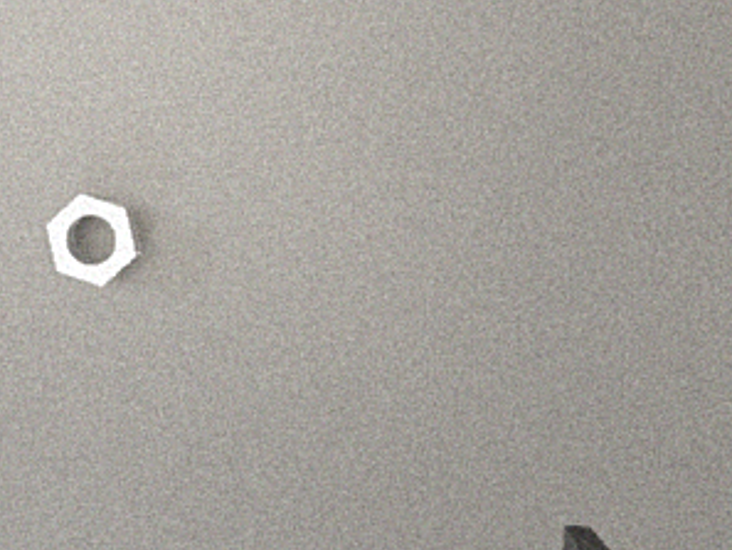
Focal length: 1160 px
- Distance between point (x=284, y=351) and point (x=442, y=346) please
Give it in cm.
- 3.3 centimeters
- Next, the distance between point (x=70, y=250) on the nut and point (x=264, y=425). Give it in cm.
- 5.5 centimeters
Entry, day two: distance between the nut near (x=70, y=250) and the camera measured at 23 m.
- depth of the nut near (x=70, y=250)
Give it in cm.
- That 23 m doesn't fit this picture. I'd estimate 23.3 centimeters.
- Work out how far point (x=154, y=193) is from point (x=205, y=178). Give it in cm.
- 1.1 centimeters
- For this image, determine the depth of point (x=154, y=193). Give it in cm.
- 23.8 centimeters
